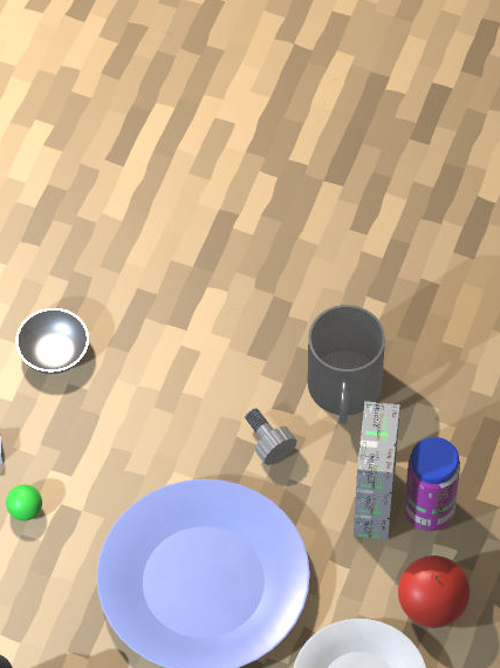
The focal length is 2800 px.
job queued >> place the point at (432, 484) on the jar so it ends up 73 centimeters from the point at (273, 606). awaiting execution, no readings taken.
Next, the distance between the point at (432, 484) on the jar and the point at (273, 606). Measured in 3D, the distance from the point at (432, 484) on the jar to the point at (273, 606) is 24 centimeters.
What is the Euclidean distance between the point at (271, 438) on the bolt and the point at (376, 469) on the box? A straight line from the point at (271, 438) on the bolt to the point at (376, 469) on the box would be 20 centimeters long.
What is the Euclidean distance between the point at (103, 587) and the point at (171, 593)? Between the point at (103, 587) and the point at (171, 593), the distance is 8 centimeters.
